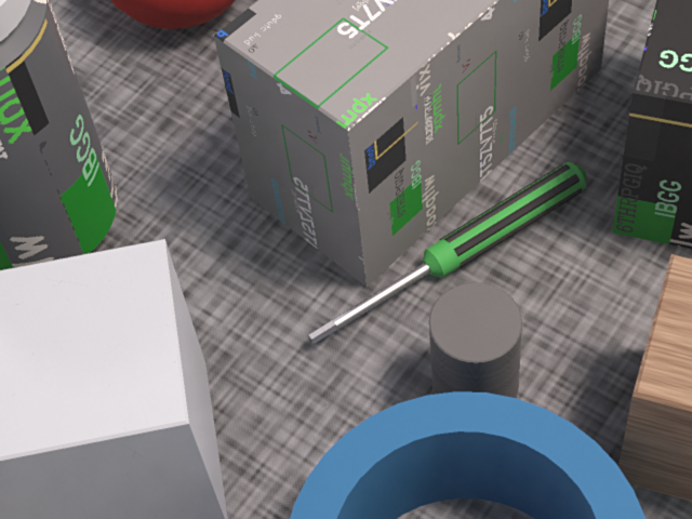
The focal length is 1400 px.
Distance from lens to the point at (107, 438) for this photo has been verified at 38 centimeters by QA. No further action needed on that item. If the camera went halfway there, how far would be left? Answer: 19 centimeters
